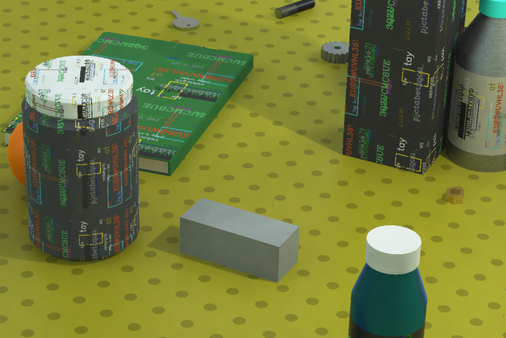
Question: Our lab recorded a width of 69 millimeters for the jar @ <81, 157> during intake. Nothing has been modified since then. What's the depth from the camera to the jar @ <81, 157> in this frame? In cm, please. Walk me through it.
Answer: Physical size ≈ 6.9 cm (given)
Edge pixels: (25, 160), (138, 156)
Size in the image = sqrt((138 - 25)^2 + (160 - 156)^2) = 113 px
Focal length ≈ 1450 px
Distance = focal length * physical size / size in the image = 1450 * 6.9 / 113 = 88.5 cm
